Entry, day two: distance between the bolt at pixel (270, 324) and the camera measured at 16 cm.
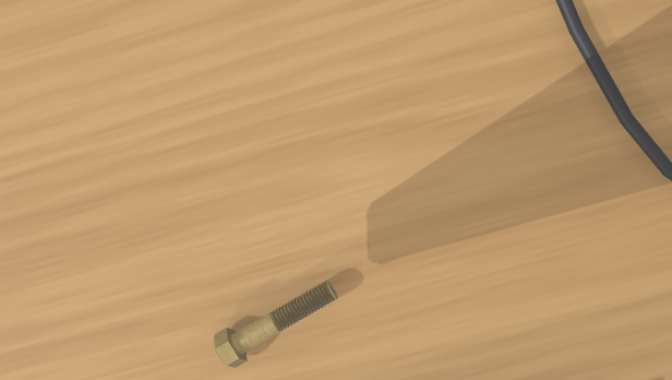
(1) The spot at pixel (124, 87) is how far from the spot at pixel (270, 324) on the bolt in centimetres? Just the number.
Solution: 7.4
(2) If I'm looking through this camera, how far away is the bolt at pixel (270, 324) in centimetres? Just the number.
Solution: 16
